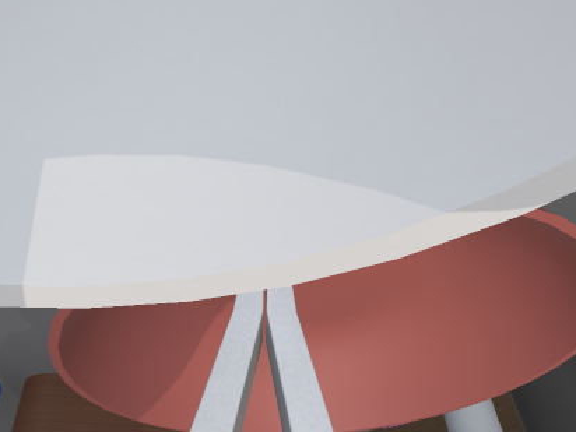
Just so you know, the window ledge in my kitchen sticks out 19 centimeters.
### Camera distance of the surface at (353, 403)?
23.9 centimeters

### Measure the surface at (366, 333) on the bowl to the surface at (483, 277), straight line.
6.6 centimeters

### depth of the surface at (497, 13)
3.1 centimeters

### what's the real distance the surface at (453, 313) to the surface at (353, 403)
7.3 centimeters

